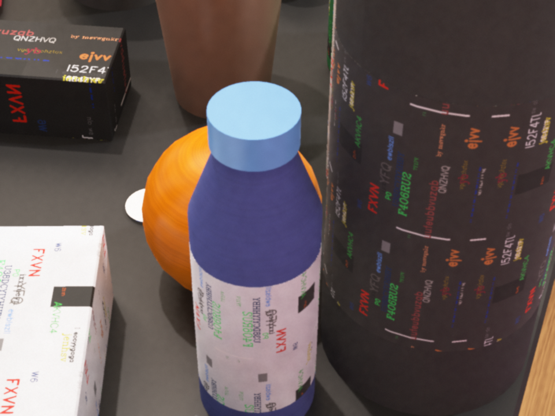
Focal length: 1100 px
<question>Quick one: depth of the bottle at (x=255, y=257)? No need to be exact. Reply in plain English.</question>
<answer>It's about 36 cm away.</answer>
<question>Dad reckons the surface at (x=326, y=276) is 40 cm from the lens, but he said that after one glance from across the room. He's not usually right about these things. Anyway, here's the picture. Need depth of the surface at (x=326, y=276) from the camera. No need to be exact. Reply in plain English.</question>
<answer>Its depth is about 43 cm.</answer>
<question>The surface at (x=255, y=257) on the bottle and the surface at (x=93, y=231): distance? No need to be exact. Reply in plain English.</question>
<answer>approx 11 cm</answer>
